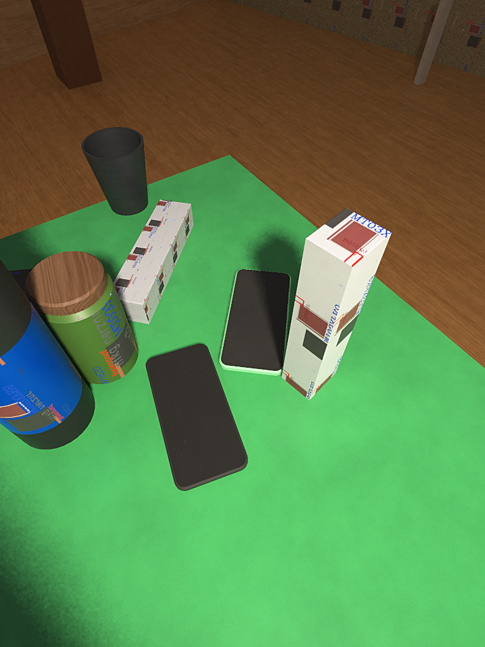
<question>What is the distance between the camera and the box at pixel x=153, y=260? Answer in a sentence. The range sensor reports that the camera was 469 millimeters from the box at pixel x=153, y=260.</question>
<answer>That's given as 469 millimeters.</answer>
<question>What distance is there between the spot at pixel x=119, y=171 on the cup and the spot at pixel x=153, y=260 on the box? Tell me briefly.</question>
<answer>Straight line: 140 millimeters.</answer>
